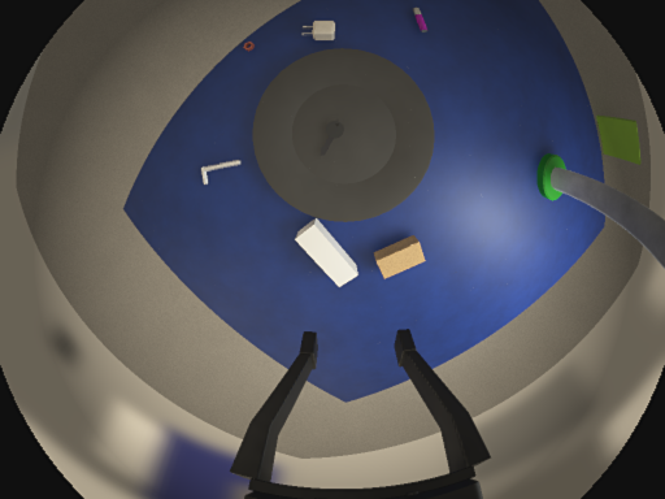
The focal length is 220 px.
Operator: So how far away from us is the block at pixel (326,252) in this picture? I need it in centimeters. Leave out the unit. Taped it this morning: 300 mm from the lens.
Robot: 30
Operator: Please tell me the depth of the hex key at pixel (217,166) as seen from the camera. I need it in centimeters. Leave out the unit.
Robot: 26.9
